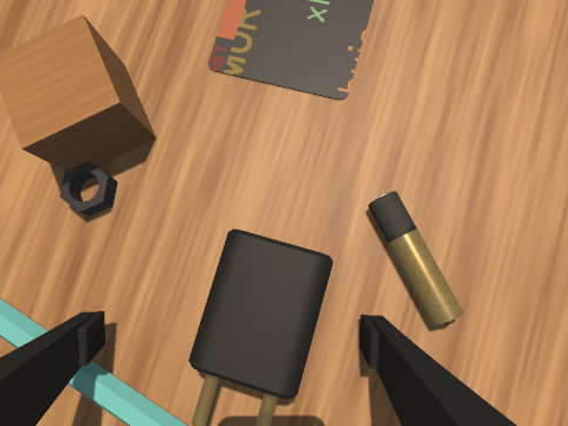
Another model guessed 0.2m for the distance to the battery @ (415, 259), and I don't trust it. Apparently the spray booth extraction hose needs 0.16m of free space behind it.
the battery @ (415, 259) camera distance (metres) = 0.15
